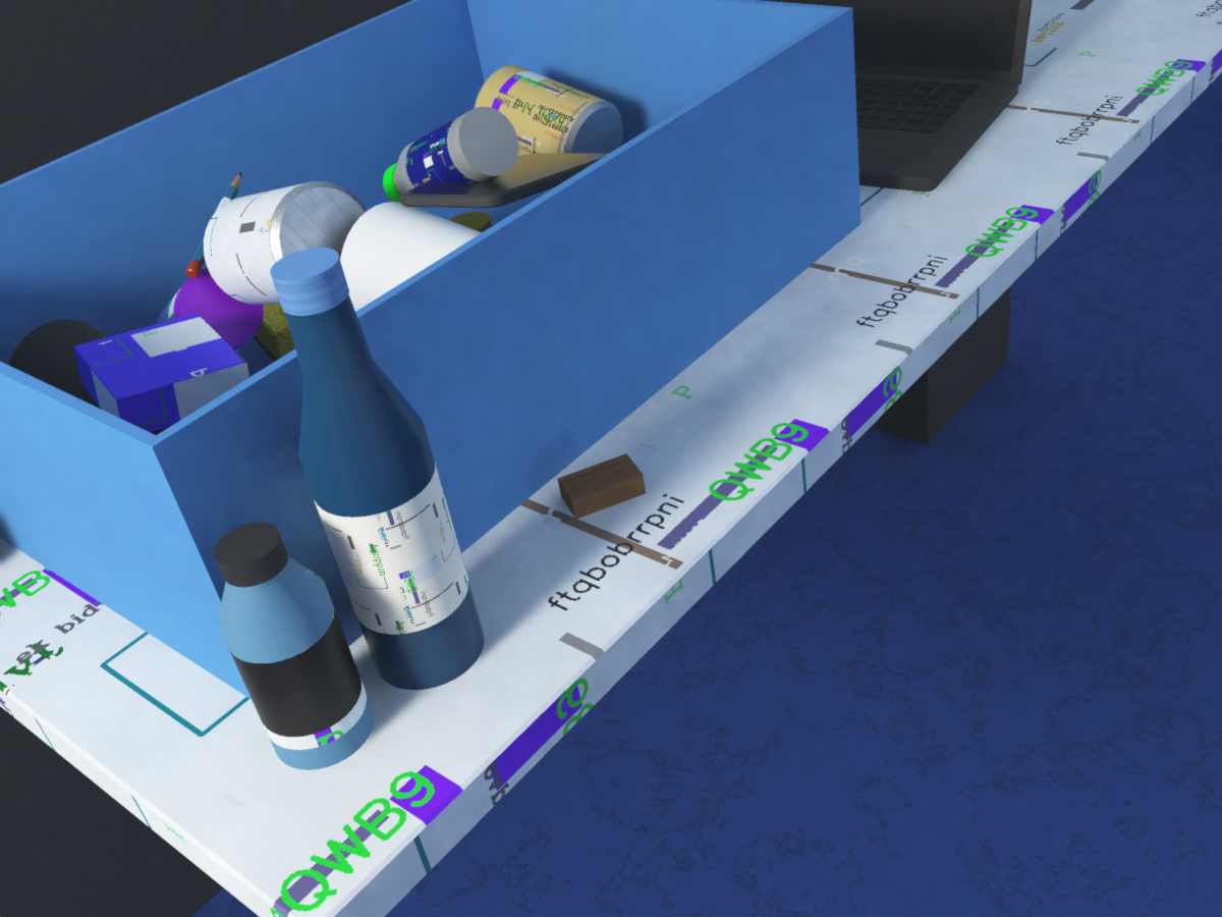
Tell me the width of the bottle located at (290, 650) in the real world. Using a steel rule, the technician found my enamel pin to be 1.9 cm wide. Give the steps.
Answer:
Depth ≈ 58.5 cm
Edges: (237, 667), (339, 622)
Size in the image = √((339 − 237)² + (667 − 622)²) = 111 px
Focal length ≈ 1260 px
Physical size = depth × size in the image ÷ focal length = 58.5 × 111 ÷ 1260 = 5.2 cm
